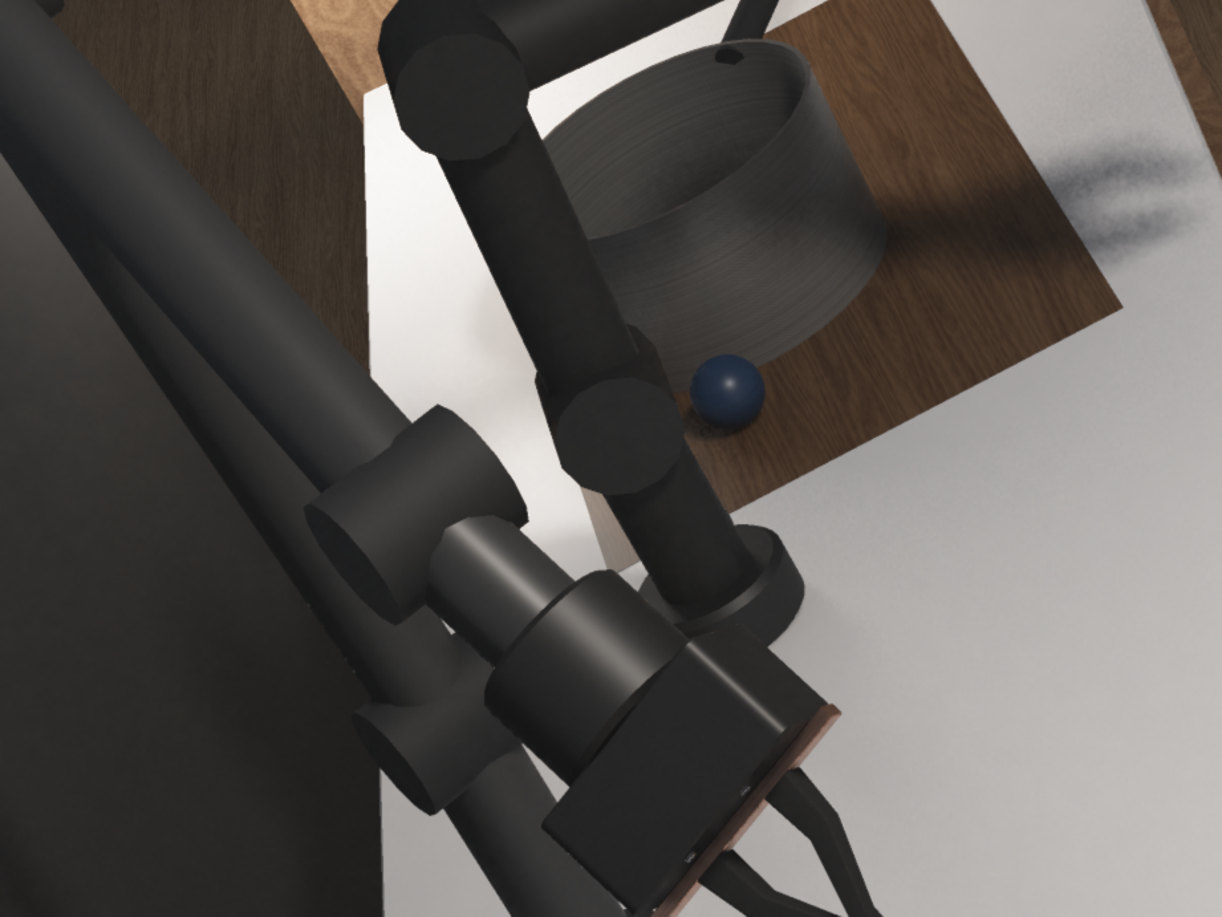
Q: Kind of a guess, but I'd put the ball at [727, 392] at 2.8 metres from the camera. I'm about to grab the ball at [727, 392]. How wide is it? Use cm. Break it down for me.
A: Depth ≈ 243.3 cm
Edge pixels: (690, 392), (764, 392)
Size in the image = 764 - 690 = 74 px
Focal length ≈ 4320 px
Physical size = depth × size in the image / focal length = 243.3 × 74 / 4320 = 4.2 cm
